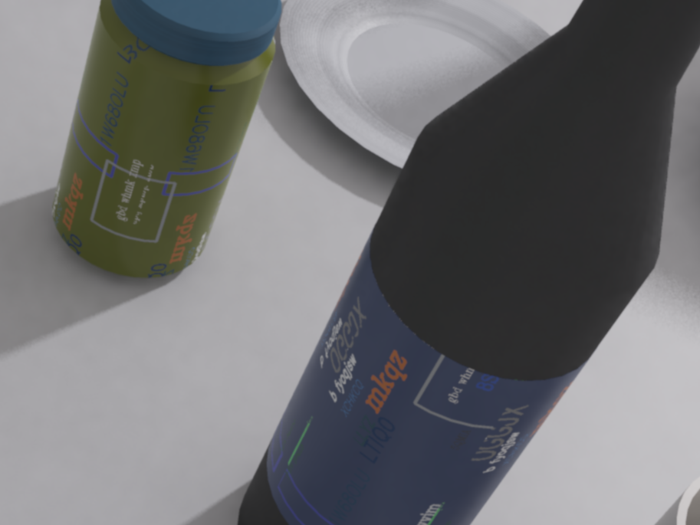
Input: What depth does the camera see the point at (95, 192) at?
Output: 51.5 cm
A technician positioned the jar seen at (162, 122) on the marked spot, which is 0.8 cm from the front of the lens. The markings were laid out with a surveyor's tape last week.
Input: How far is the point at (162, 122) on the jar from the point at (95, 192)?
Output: 5.1 cm
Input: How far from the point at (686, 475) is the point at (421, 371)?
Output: 24.9 cm
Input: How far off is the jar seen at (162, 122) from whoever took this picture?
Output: It looks closer to 48.2 cm, so I'd double-check that 0.8 cm.
